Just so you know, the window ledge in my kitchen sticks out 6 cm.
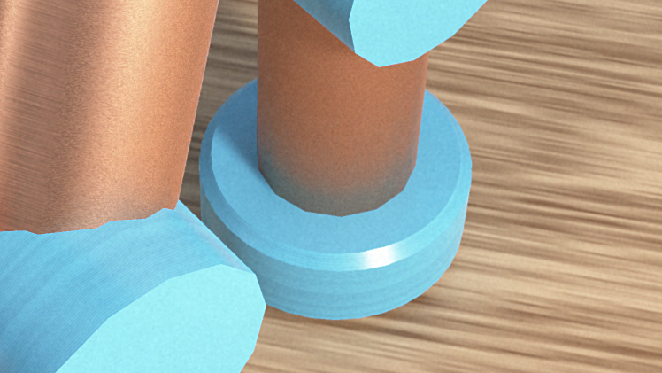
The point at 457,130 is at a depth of 59 cm.
